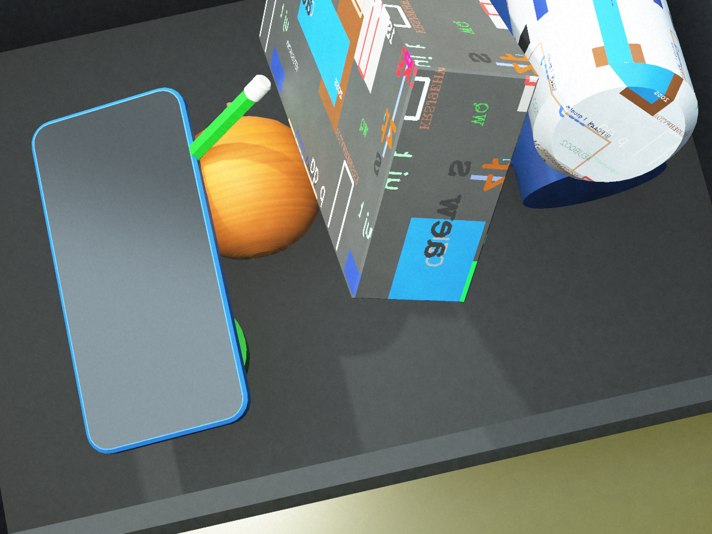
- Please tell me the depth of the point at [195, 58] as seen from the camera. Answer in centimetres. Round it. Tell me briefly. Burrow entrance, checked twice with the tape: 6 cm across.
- Measured from the camera, the point at [195, 58] is 70 cm away.
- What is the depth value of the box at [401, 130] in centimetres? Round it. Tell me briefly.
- The camera is separated from the box at [401, 130] by 44 cm.
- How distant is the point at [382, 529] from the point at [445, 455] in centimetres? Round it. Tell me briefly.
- Straight-line distance, the point at [445, 455] to the point at [382, 529]: 12 cm.
